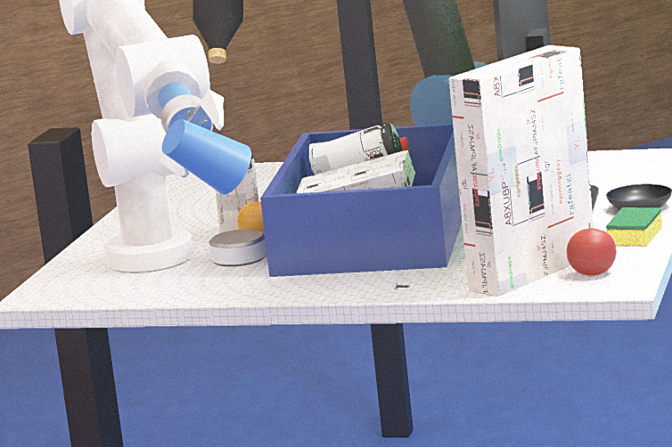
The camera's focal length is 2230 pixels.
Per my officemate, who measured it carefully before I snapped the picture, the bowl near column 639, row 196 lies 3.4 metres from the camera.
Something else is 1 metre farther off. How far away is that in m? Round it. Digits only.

4.4

